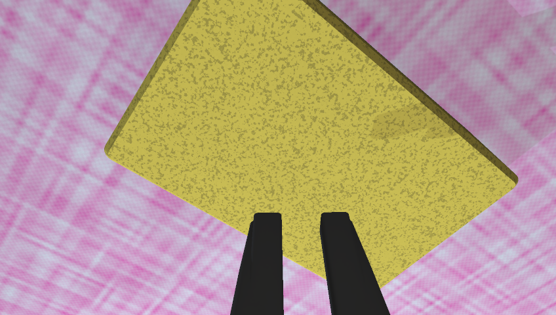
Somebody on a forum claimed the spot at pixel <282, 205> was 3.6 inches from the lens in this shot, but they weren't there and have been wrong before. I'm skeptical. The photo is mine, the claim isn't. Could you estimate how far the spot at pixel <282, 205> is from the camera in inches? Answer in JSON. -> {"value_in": 4.7}
